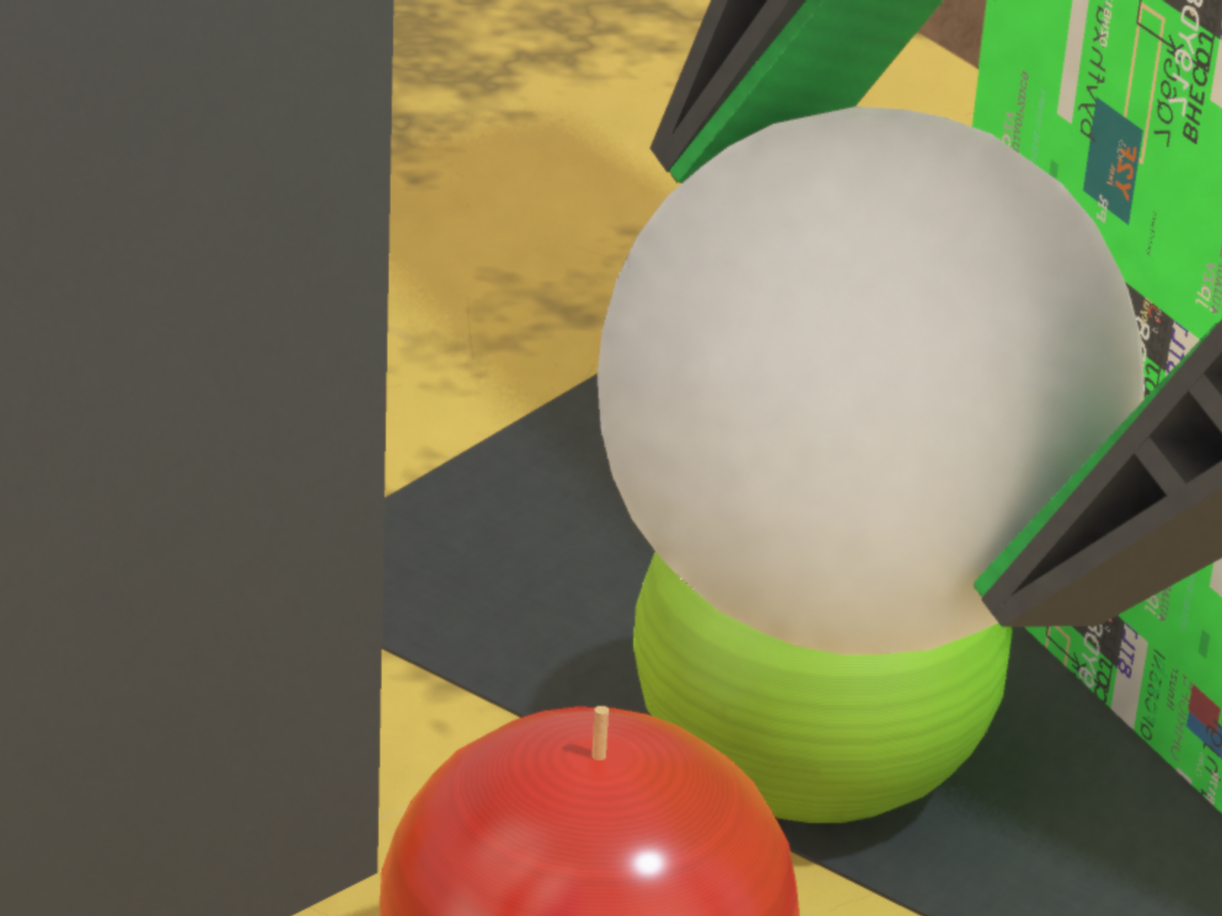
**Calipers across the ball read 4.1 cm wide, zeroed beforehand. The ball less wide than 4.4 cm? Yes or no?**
yes

